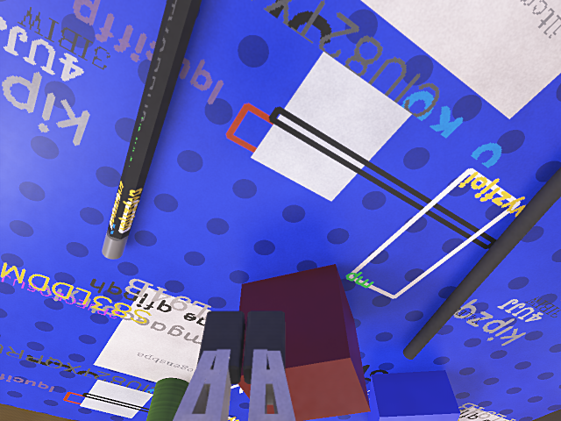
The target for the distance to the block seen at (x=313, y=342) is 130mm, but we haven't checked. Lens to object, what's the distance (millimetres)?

The z-distance from the camera to the block seen at (x=313, y=342) is 142mm.

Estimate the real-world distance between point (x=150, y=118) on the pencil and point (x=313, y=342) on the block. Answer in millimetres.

Measured point to point, point (x=150, y=118) on the pencil and point (x=313, y=342) on the block are 97mm apart.

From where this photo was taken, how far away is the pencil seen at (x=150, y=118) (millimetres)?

The distance from the camera to the pencil seen at (x=150, y=118) is 116mm.

